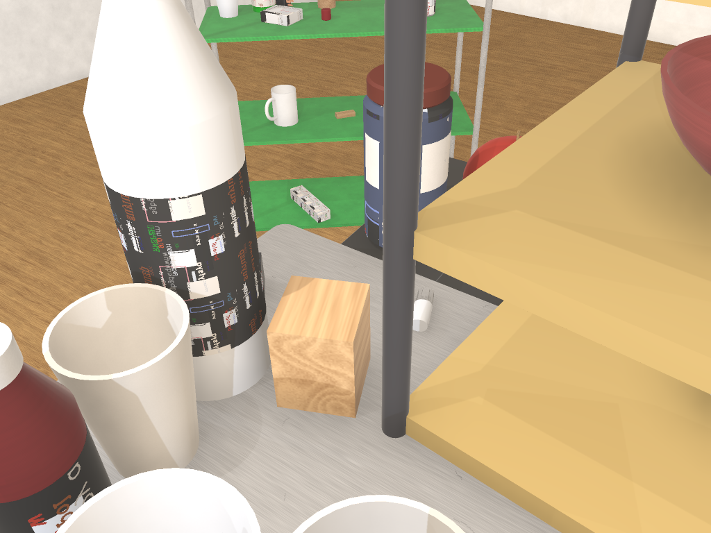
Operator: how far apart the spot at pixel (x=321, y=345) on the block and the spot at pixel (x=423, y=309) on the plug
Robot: ~11.7 cm
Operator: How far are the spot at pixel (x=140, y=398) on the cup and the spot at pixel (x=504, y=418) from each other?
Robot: Somewhere around 20.2 cm.
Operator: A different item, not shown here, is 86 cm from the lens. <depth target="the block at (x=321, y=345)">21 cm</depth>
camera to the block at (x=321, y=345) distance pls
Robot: 21 cm, as you mentioned.
